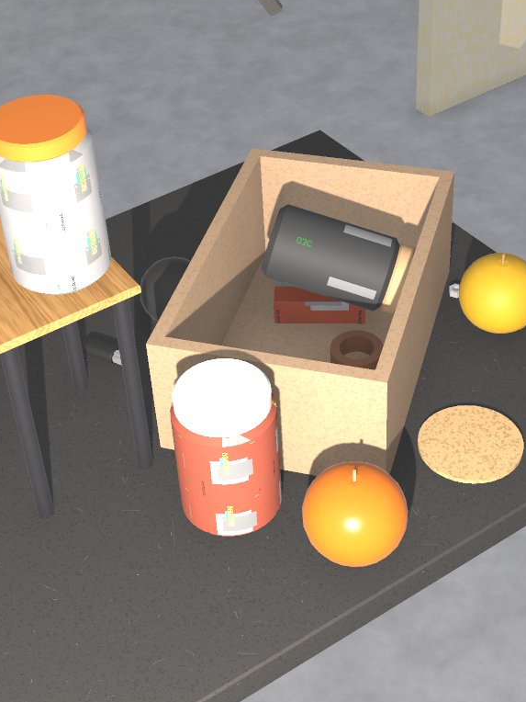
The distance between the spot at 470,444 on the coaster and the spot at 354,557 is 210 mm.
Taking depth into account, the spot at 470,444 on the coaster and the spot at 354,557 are 210 mm apart.
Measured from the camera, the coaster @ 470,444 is 1278 mm away.
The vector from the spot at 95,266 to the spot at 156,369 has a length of 154 mm.
